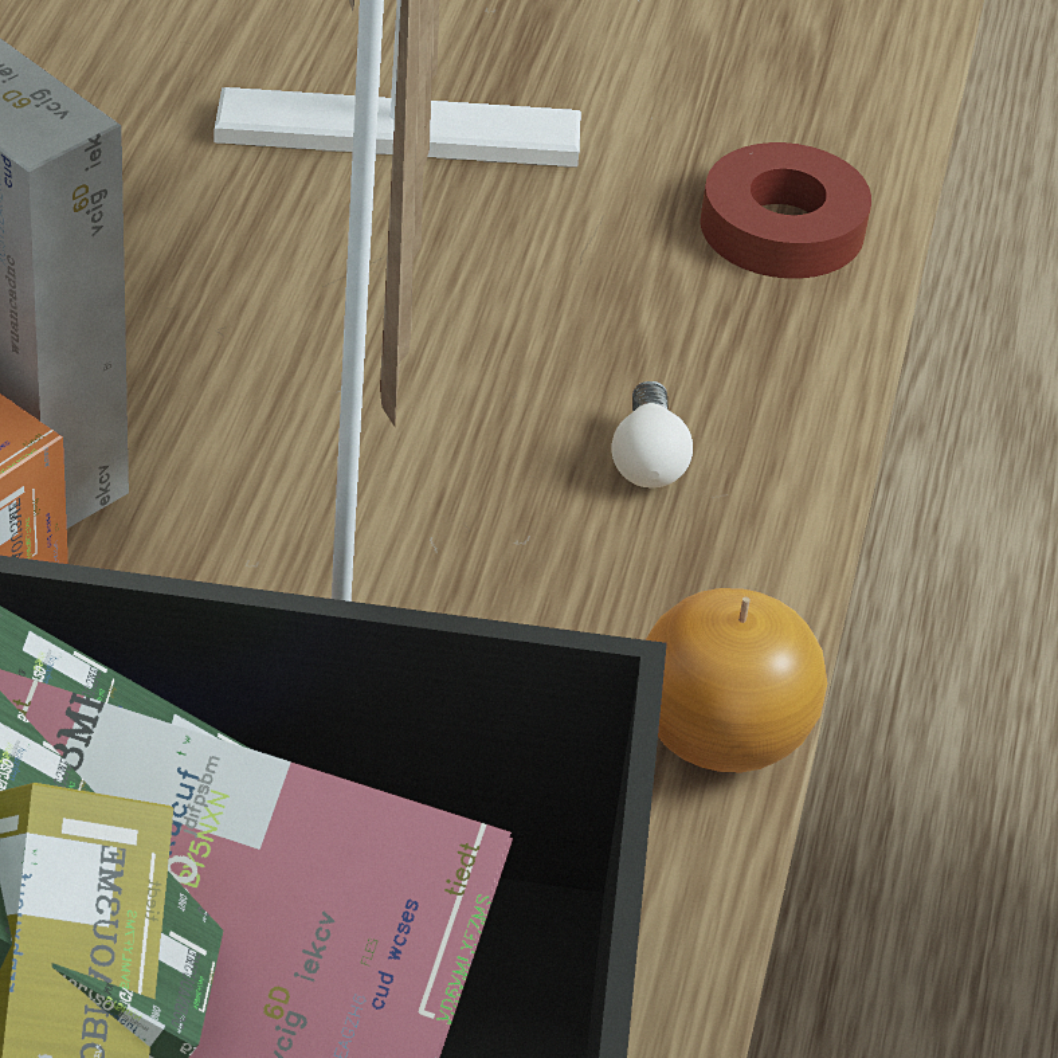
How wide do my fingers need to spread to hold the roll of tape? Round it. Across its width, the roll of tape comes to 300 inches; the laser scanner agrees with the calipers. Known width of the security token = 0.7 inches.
About 3 inches, going by the photo. Is 300 inches a typo?
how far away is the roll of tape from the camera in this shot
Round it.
Roughly 48 inches
